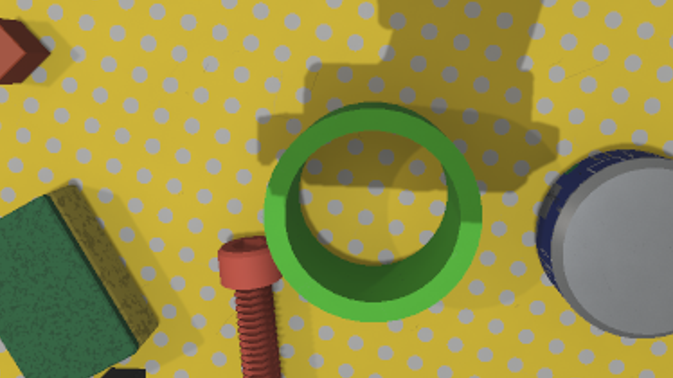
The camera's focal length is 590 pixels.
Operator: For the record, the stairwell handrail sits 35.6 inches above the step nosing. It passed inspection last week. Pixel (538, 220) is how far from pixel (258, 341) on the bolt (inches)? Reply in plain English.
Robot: The segment joining pixel (258, 341) on the bolt and pixel (538, 220) has a length of 5.9 inches.
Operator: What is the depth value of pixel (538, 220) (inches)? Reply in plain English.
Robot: Pixel (538, 220) is at a depth of 11.5 inches.
